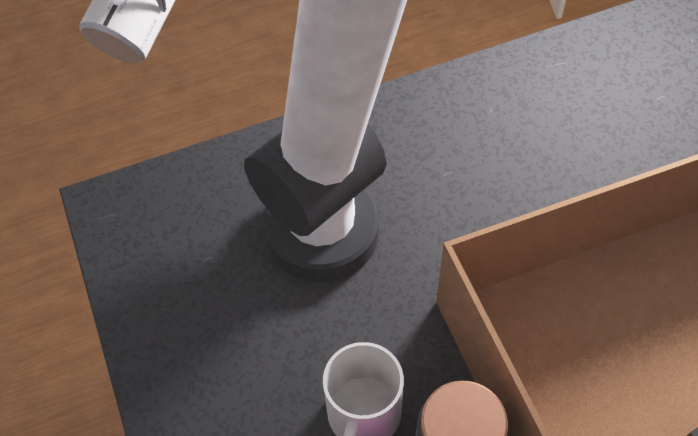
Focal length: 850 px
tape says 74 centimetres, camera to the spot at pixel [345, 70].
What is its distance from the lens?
74 centimetres.
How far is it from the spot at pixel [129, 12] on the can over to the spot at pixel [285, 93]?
173.1 centimetres.
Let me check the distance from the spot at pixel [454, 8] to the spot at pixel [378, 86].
230.9 centimetres.
